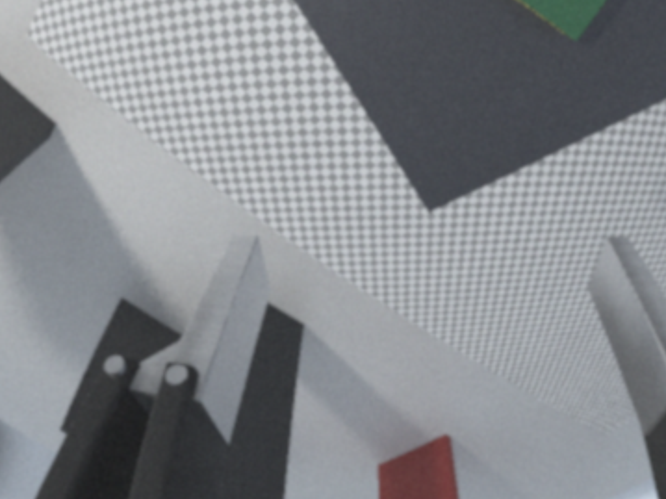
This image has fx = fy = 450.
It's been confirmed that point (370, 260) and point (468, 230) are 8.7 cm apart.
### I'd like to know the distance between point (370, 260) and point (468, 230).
8.7 cm.

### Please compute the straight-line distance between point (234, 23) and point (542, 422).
201.5 cm.

